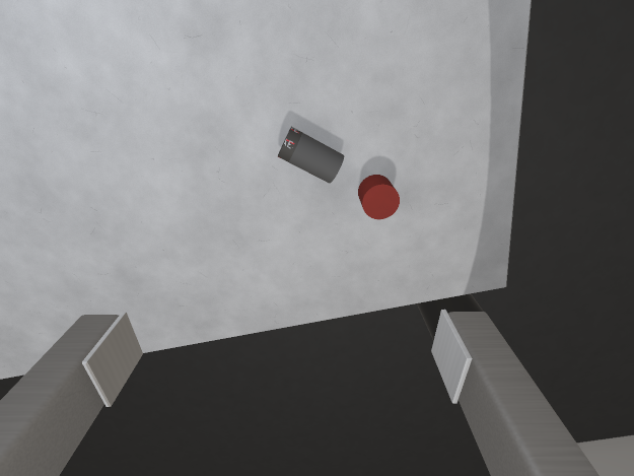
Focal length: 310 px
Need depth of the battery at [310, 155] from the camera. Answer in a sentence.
The battery at [310, 155] is at a depth of 30.3 centimeters.
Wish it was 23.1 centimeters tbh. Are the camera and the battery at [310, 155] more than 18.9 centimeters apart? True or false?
true
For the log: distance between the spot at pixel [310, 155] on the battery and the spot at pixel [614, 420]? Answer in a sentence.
The Euclidean distance from the spot at pixel [310, 155] on the battery to the spot at pixel [614, 420] measures 244.1 centimeters.
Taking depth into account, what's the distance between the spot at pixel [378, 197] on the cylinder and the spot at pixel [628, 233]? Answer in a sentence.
Going straight from the spot at pixel [378, 197] on the cylinder to the spot at pixel [628, 233] covers 137 centimeters.
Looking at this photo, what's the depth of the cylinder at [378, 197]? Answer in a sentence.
The range from the camera to the cylinder at [378, 197] is 32.2 centimeters.
